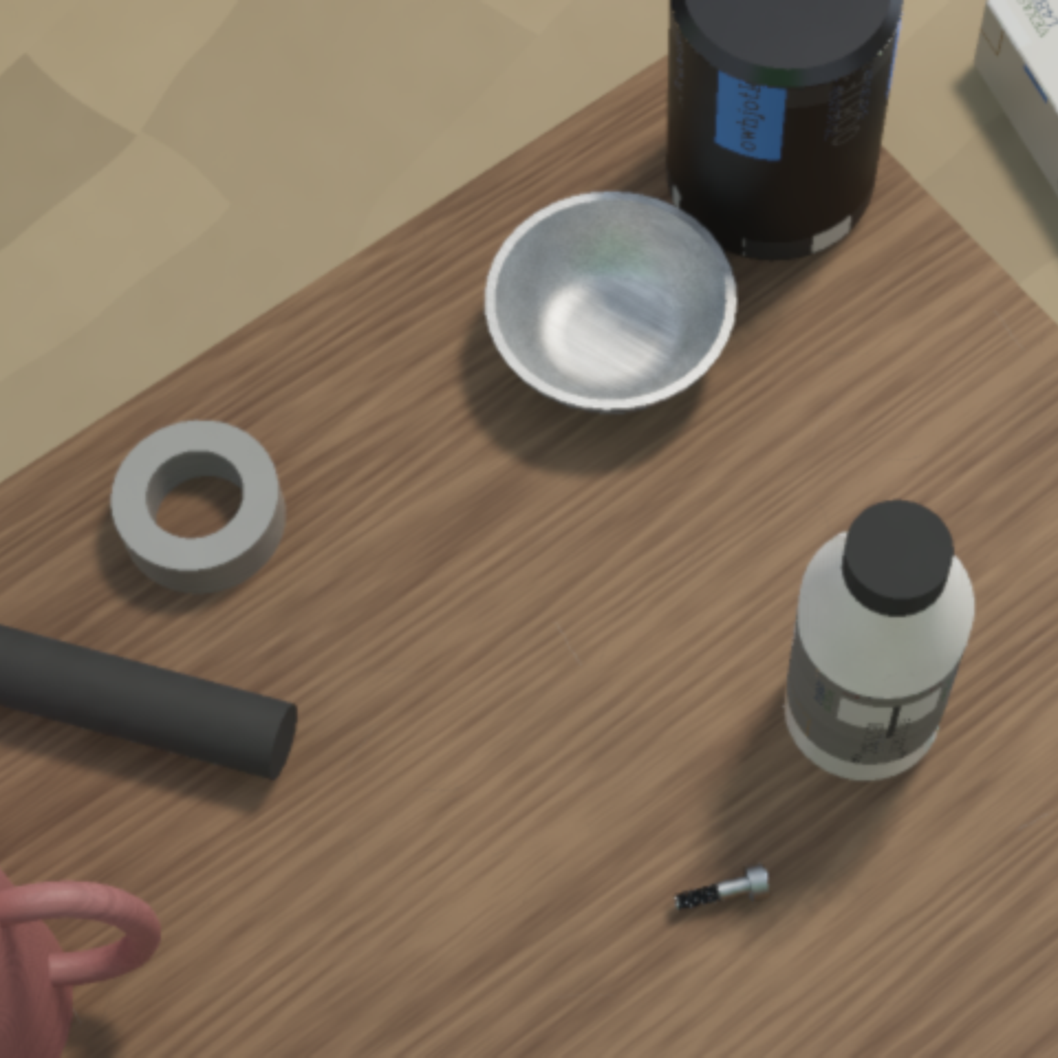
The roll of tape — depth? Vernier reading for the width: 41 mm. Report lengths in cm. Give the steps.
True size = 4.1 cm (given)
Edge pixels: (124, 544), (274, 469)
Size in the image = √((274 − 124)² + (544 − 469)²) = 168 px
Focal length ≈ 2410 px
Depth = focal length × true size ÷ size in the image = 2410 × 4.1 ÷ 168 = 58.8 cm
